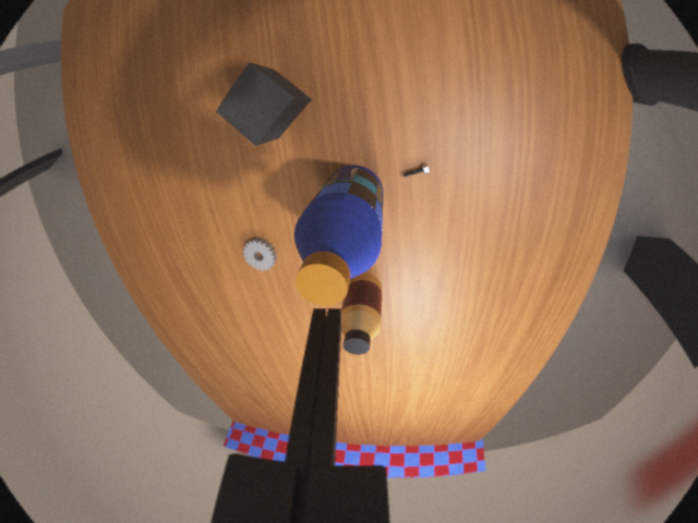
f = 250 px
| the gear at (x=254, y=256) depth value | 33.9 centimetres |
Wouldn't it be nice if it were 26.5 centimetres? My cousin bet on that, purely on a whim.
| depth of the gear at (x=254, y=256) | 33.9 centimetres |
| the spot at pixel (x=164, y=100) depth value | 23 centimetres |
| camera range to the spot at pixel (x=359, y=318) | 27.7 centimetres |
